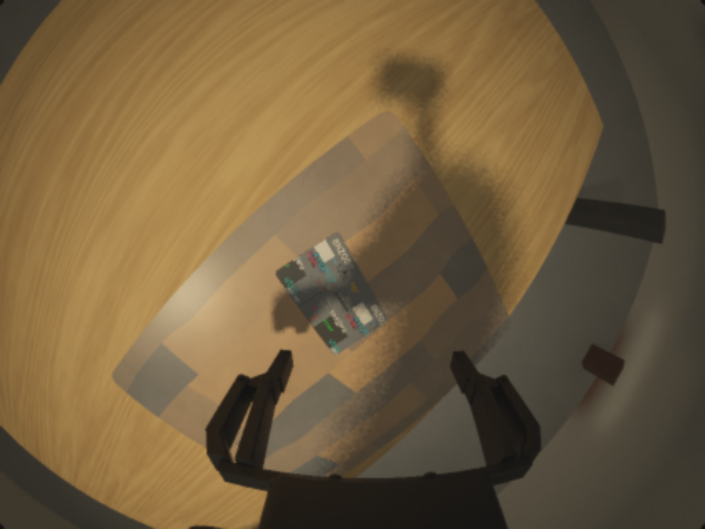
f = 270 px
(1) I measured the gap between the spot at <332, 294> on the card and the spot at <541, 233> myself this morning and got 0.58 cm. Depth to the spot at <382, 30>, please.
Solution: ~16.3 cm
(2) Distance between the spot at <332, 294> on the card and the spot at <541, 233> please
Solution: 0.58 cm can't be right. It looks like about 25.2 cm.
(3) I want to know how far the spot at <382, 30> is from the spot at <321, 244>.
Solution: ~18.4 cm
